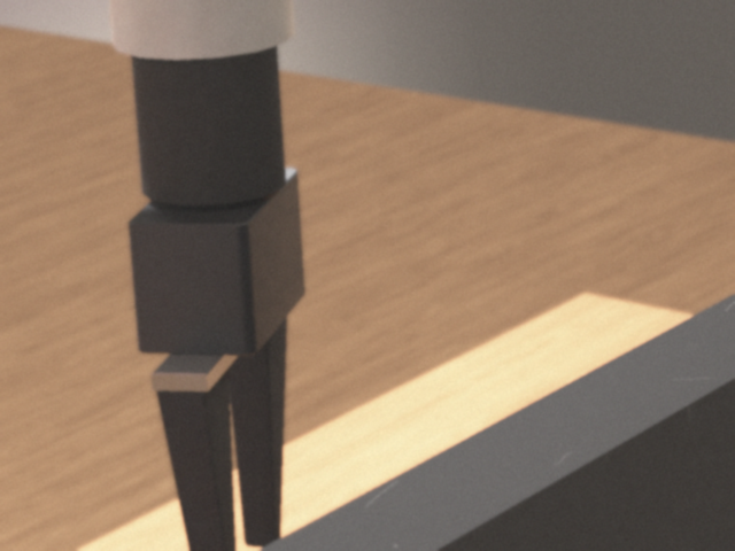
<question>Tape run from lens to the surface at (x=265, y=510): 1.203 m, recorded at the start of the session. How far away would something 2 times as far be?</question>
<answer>2.406 m</answer>
